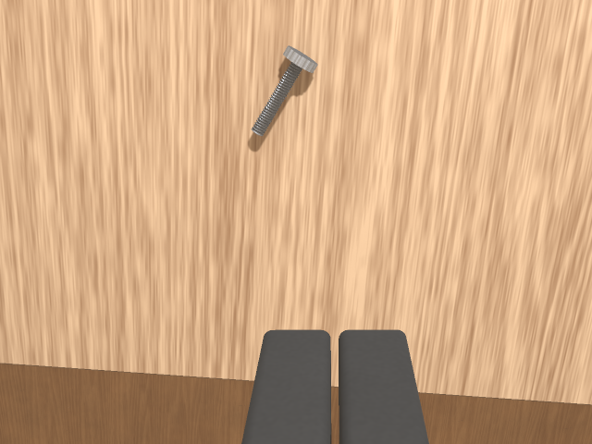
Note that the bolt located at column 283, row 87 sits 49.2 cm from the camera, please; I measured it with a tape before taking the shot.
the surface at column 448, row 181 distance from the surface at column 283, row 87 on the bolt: 15.2 cm.
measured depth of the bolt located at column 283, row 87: 49.2 cm.
